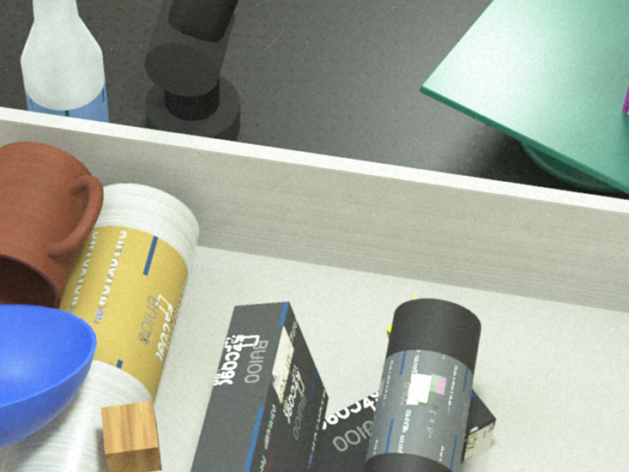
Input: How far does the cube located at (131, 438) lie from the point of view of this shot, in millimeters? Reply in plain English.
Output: Depth: 1077 millimeters.
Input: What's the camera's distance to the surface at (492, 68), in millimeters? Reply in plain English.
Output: Somewhere near 1307 millimeters.
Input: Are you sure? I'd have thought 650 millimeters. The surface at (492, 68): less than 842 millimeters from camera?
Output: No
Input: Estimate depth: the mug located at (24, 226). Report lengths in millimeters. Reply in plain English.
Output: Close to 1153 millimeters.
